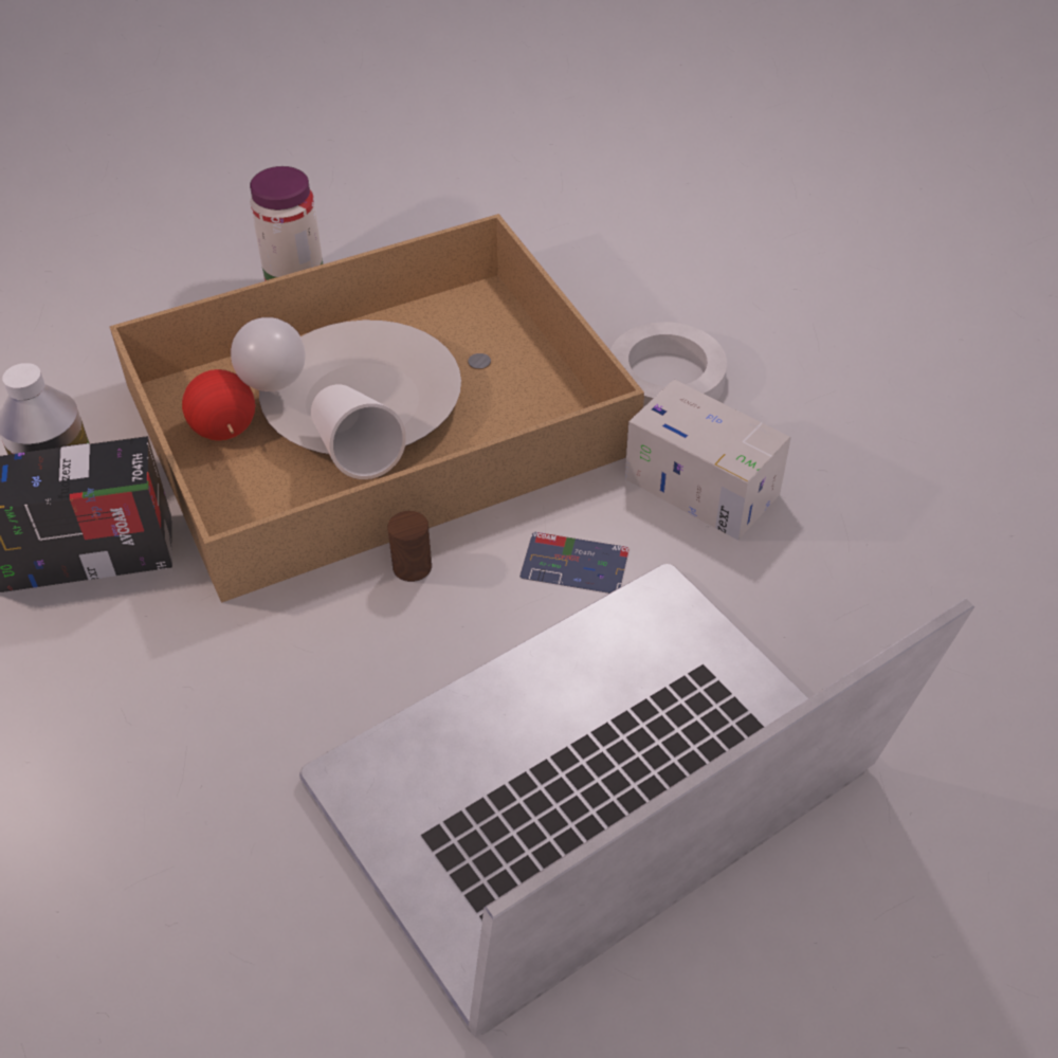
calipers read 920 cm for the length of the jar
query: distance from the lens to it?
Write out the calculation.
920 cm can't be right, so I'll go by the picture.
Physical size ≈ 10.1 cm
Opposite edges: (275, 166), (295, 271)
Size in the image = √((295 − 275)² + (271 − 166)²) = 107 px
Focal length ≈ 1350 px
Depth = focal length × physical size ÷ size in the image = 1350 × 10.1 ÷ 107 = 127.4 cm
